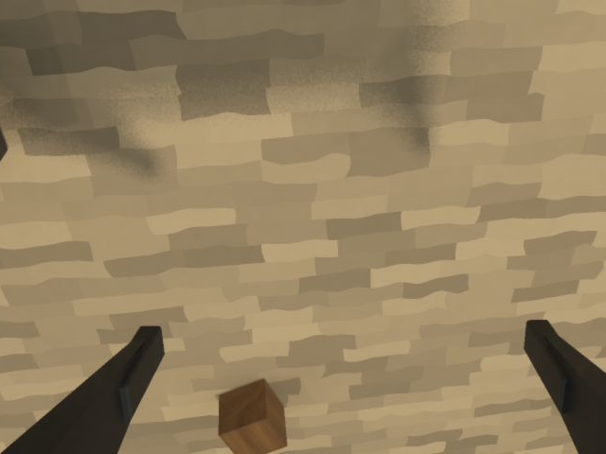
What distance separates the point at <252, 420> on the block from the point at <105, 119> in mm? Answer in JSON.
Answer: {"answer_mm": 152}
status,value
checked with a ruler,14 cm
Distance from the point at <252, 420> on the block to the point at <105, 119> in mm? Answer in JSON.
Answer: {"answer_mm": 140}
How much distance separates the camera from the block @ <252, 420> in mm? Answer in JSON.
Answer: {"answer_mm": 258}
